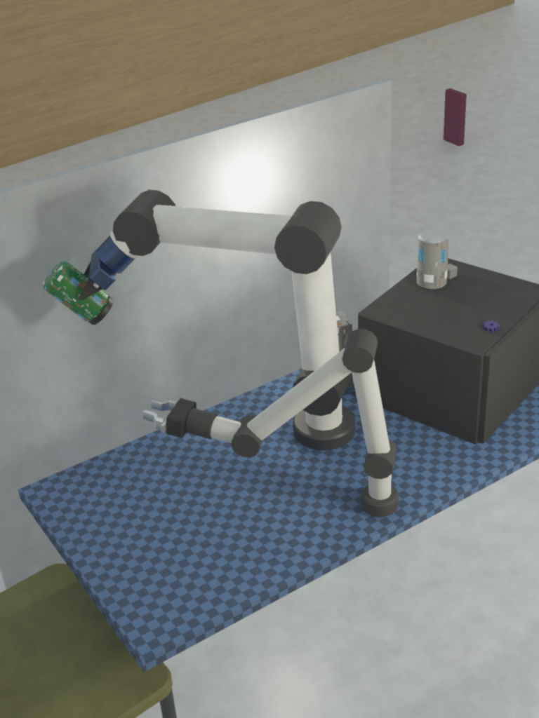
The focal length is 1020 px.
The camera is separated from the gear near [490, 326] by 2.11m.
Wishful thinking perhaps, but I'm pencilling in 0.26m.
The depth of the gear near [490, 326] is 2.11m.
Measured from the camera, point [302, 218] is 1.92m away.
